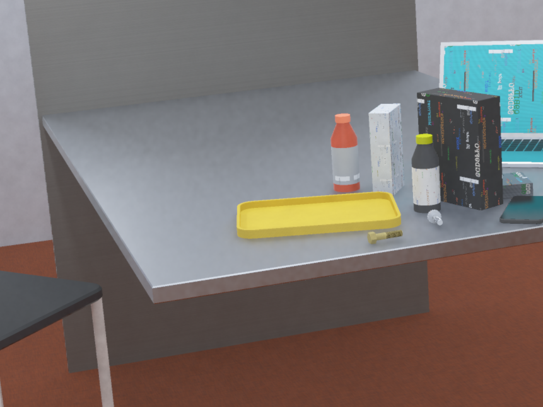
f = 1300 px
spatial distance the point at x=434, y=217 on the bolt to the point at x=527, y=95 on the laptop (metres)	0.7
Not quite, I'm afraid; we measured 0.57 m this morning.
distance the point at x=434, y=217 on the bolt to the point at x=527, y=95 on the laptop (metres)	0.57
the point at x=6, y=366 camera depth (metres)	3.21
